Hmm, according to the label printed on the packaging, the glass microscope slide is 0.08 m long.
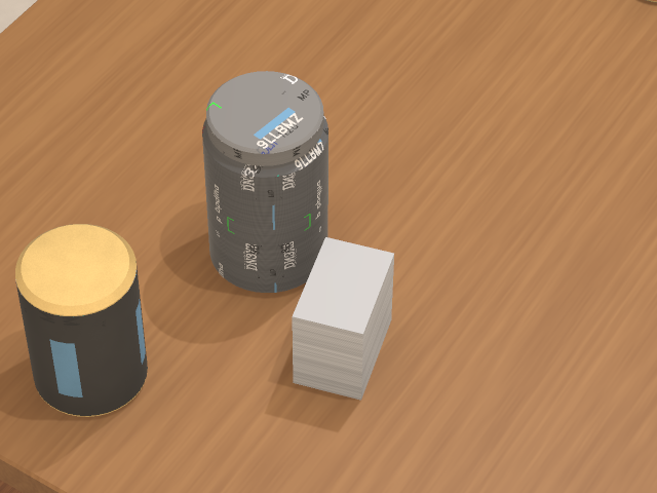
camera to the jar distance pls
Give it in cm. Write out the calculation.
Physical span ≈ 15.2 cm
Edge pixels: (265, 71), (265, 292)
Apparent span = 292 - 71 = 221 px
Focal length ≈ 1910 px
Depth = focal length × physical span / apparent span = 1910 × 15.2 / 221 = 131.4 cm
